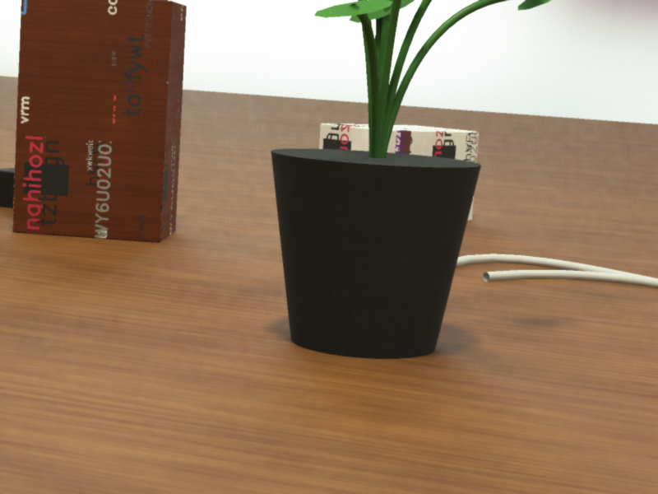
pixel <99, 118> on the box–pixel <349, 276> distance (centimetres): 38.3
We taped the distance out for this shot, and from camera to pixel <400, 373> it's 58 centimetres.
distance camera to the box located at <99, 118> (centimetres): 92.9
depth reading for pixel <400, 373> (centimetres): 58
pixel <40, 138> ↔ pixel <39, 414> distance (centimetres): 48.3
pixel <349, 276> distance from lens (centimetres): 59.6
